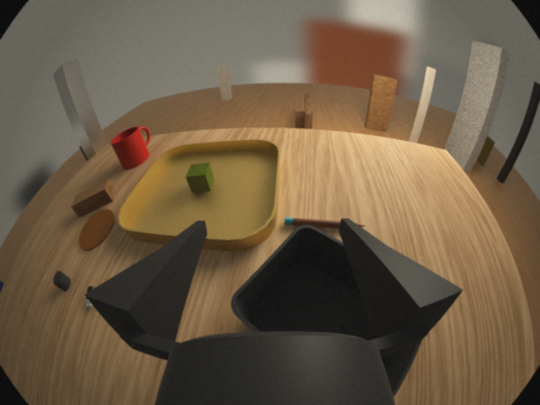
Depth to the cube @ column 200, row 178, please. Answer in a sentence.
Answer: The camera sees the cube @ column 200, row 178 at a depth of 288 mm.
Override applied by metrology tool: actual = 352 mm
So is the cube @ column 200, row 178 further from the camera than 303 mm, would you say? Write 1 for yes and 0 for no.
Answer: 1
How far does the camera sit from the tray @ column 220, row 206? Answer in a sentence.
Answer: The depth of the tray @ column 220, row 206 is 345 mm.
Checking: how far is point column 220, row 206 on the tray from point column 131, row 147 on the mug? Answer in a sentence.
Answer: A string stretched from point column 220, row 206 on the tray to point column 131, row 147 on the mug would measure 364 mm.
